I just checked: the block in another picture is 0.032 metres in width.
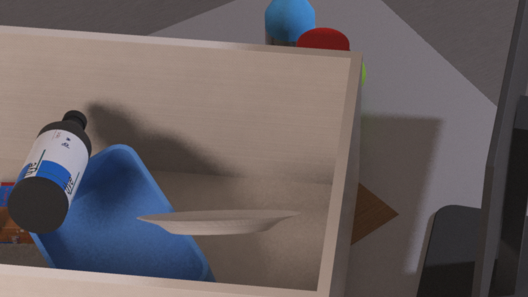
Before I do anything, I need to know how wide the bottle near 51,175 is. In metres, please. Approximately 0.07 meters.
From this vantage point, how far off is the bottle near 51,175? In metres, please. The depth is 1.82 meters.
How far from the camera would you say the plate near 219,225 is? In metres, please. Depth: 1.76 meters.
